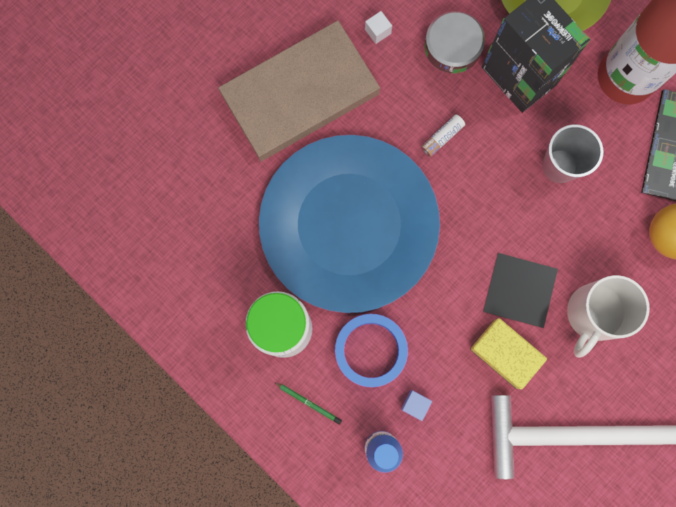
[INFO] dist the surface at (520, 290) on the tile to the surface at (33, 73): 788 mm.
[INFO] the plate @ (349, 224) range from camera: 1159 mm.
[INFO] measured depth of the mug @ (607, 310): 1140 mm.
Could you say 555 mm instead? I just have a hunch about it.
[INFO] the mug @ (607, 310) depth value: 1140 mm.
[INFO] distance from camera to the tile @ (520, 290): 1146 mm.
